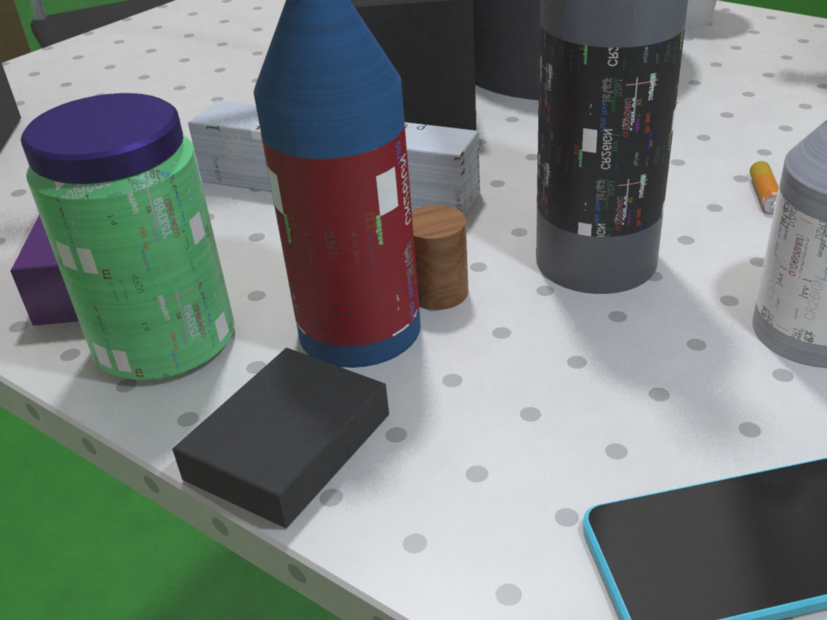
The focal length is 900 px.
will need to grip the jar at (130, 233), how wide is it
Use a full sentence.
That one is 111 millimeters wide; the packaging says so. Width-wise, the jar at (130, 233) comes in at 111 millimeters.
